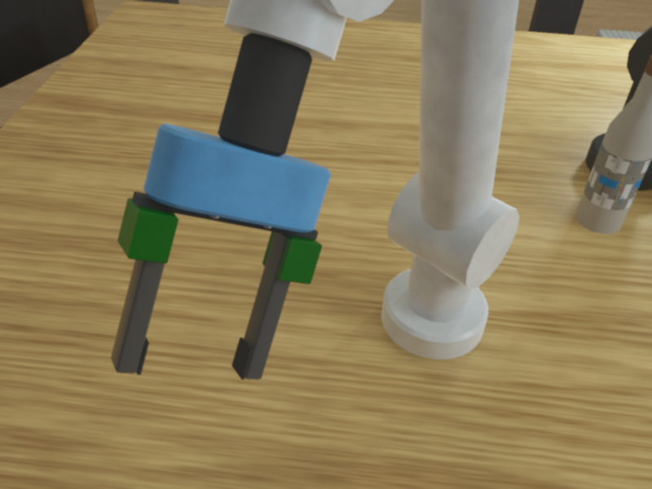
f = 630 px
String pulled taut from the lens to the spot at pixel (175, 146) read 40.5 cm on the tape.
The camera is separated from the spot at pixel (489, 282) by 90 cm.
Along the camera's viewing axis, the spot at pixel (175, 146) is 40.5 cm out.
